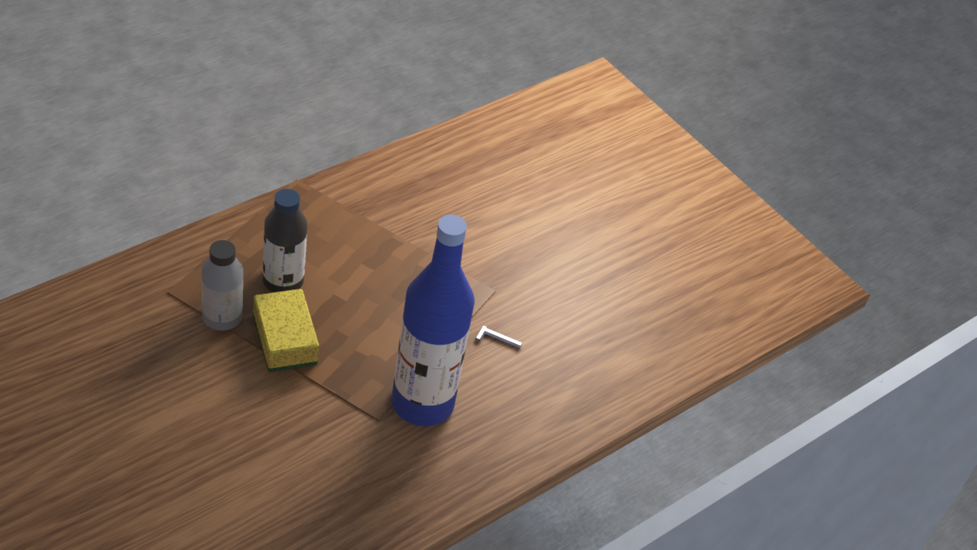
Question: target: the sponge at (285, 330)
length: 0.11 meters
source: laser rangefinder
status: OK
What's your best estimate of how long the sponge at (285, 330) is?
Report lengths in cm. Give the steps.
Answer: Actual size = 11.0 cm (from the question)
So the length is 11.0 cm.
